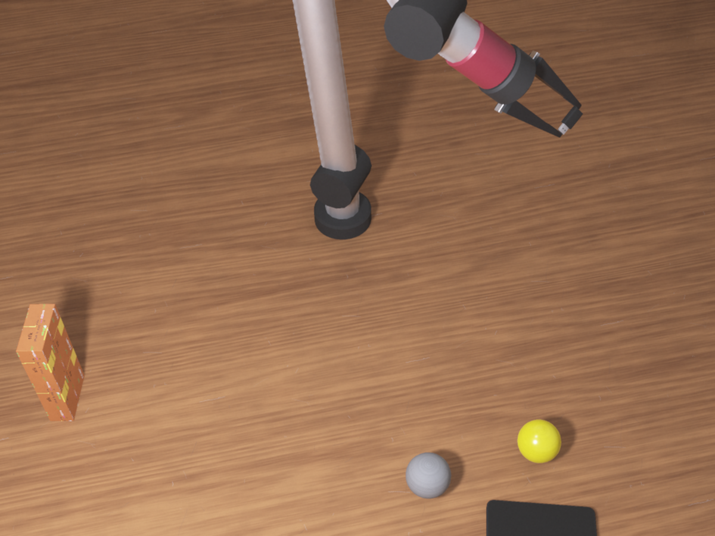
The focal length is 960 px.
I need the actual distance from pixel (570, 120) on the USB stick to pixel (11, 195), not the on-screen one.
They're about 1.08 m apart.
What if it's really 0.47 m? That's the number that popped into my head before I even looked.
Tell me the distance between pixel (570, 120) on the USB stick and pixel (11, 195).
Close to 1.08 m.
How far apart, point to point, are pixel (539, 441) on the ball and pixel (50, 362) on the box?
0.73 m or so.
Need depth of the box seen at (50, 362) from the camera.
It's about 1.41 m away.
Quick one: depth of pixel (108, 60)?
It's 2.13 m away.
